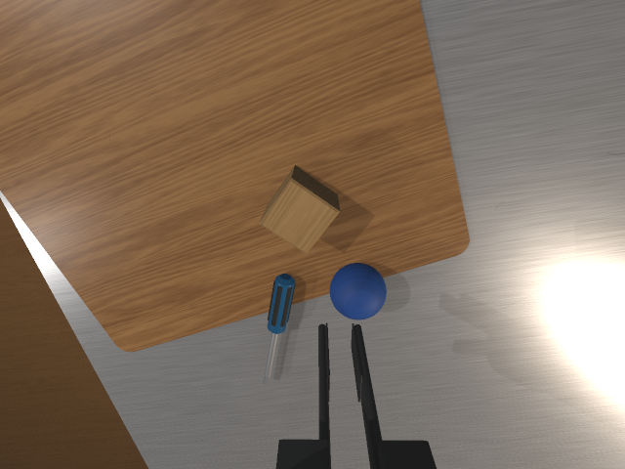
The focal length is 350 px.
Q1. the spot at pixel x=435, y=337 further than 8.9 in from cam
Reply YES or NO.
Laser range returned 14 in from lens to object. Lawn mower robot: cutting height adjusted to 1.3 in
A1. YES

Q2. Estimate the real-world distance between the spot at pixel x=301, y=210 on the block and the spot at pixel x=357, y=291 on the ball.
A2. 3.2 in

